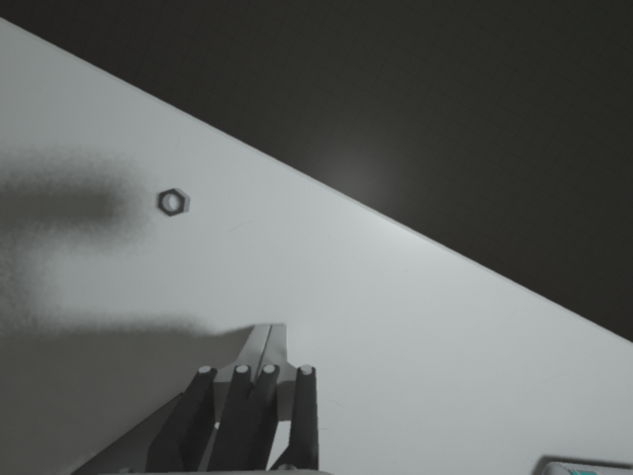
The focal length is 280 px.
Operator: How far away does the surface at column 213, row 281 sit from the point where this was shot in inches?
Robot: 6.1
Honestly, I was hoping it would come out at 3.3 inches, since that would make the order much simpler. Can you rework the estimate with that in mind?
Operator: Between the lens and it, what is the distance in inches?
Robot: 6.1
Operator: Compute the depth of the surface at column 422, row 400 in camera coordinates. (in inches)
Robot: 6.7
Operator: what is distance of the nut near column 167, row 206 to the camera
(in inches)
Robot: 5.7
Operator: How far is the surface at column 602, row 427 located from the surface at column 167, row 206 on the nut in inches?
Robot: 11.6
